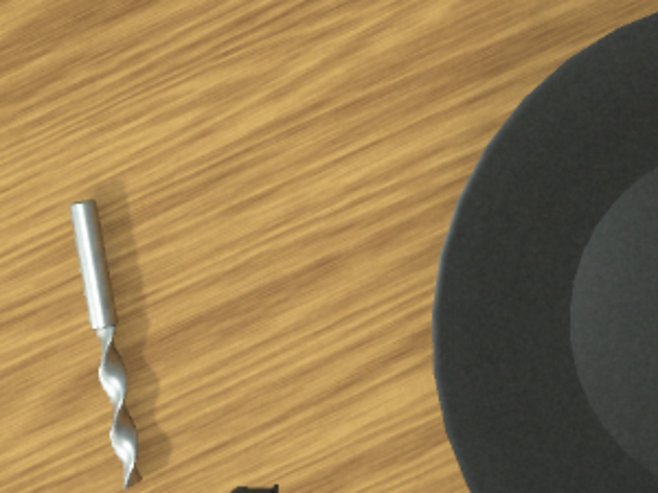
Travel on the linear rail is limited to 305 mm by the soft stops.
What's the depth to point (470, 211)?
225 mm

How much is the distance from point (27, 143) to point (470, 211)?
162 mm

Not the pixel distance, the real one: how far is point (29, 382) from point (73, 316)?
28 mm

